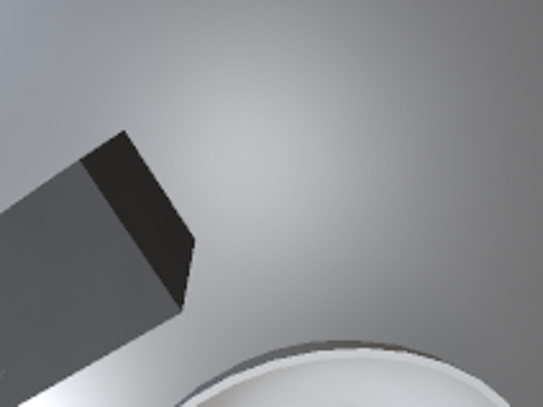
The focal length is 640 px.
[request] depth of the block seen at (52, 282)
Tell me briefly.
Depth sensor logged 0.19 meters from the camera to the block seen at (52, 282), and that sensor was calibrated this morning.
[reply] 0.19 meters, as you mentioned.
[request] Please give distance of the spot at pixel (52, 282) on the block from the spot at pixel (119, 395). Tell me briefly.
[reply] 0.123 meters
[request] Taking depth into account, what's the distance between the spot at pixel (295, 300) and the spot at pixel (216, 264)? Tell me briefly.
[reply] 0.04 meters
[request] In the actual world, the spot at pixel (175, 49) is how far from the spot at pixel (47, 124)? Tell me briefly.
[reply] I get 0.064 meters.
